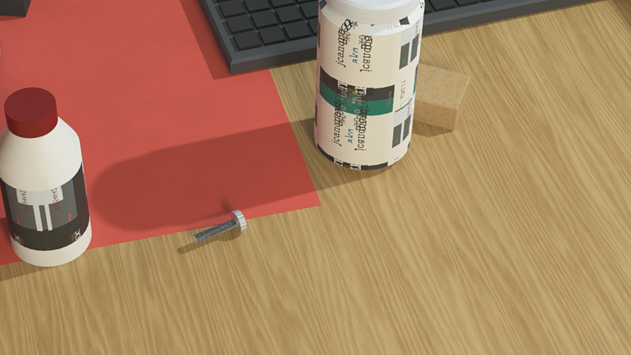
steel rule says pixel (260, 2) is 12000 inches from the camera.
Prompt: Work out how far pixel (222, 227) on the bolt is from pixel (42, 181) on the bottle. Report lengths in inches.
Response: Approx. 5 inches.

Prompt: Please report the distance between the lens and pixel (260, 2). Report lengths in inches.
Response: It looks closer to 41.3 inches, so I'd double-check that 12000 inches.

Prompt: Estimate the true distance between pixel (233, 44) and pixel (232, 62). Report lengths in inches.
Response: Approx. 0.7 inches.

